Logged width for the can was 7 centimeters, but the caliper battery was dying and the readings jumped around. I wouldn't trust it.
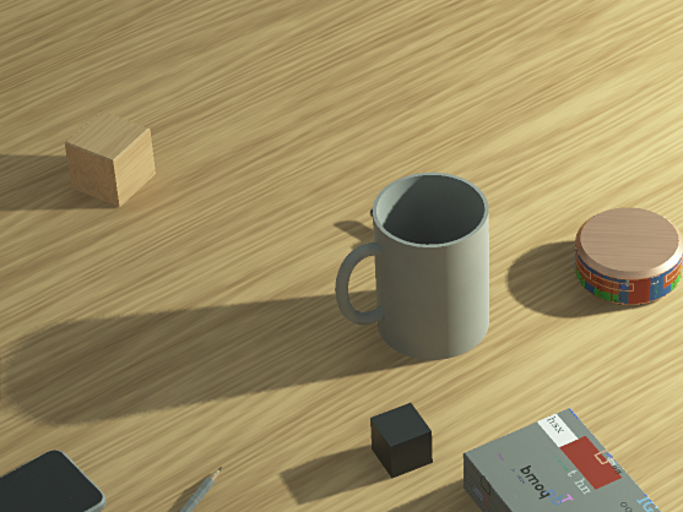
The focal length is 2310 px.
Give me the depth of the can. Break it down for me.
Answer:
Physical size: about 8.3 cm
Opposite edges: (576, 253), (682, 258)
Size in the image = sqrt((682 - 576)^2 + (258 - 253)^2) = 106 px
Depth = focal length * physical size / size in the image = 2310 * 8.3 / 106 = 180.9 cm
